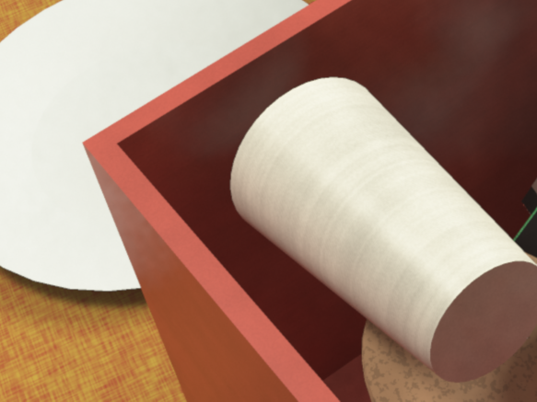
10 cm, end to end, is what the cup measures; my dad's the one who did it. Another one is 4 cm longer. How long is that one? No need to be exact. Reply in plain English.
Going by the figure you gave, it's 14 cm.
